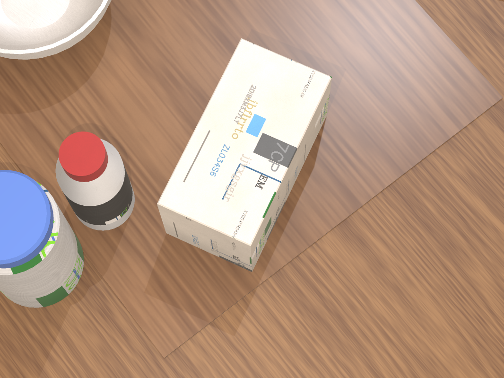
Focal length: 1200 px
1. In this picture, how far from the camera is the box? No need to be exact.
roughly 31 inches
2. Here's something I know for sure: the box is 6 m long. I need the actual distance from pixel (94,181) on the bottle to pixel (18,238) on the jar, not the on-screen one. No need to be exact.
roughly 3 inches
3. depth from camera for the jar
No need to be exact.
roughly 29 inches
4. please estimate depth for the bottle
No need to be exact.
roughly 31 inches
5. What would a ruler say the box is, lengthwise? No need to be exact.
6 m can't be right. It looks like about 6 inches.
